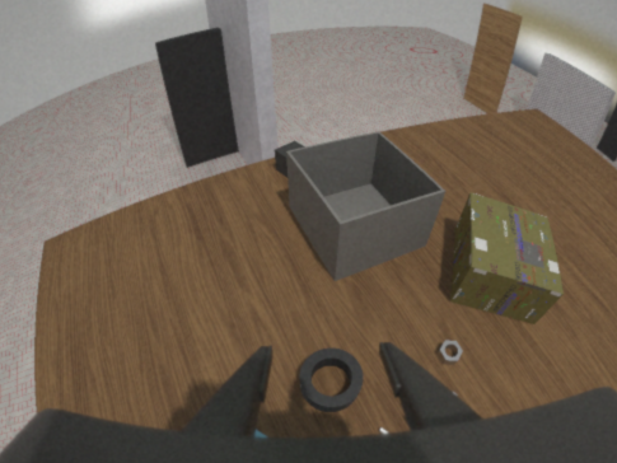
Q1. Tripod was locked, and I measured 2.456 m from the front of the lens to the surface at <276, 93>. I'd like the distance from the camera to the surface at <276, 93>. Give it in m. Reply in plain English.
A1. The distance between the lens and the surface at <276, 93> is 2.456 m.

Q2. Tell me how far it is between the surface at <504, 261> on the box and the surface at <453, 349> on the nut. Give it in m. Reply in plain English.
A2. Going straight from the surface at <504, 261> on the box to the surface at <453, 349> on the nut covers 0.092 m.

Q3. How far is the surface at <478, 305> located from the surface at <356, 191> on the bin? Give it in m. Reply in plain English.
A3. A straight line from the surface at <356, 191> on the bin to the surface at <478, 305> would be 0.202 m long.

